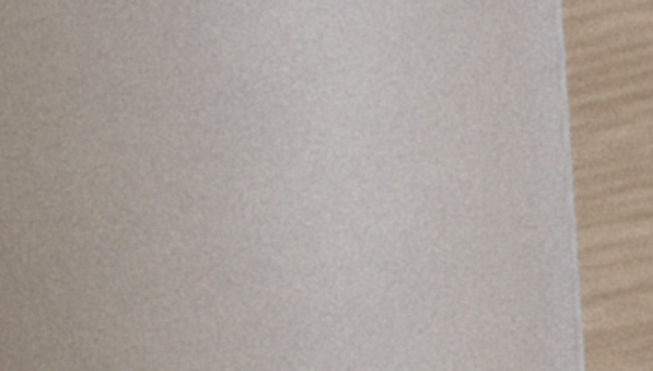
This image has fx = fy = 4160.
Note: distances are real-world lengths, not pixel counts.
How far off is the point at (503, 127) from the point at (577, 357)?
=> roughly 45 mm
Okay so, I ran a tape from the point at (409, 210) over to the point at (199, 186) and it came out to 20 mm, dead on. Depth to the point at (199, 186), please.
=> roughly 341 mm
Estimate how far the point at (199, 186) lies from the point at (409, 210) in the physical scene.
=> 20 mm
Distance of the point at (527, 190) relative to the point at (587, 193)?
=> roughly 1259 mm
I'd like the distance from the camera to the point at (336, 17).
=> roughly 333 mm
